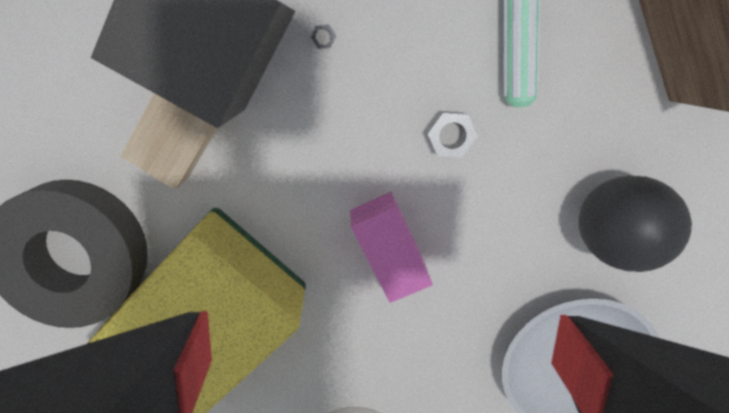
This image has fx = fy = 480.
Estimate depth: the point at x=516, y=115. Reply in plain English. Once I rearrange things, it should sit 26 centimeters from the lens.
Roughly 22.4 centimeters from the viewpoint.

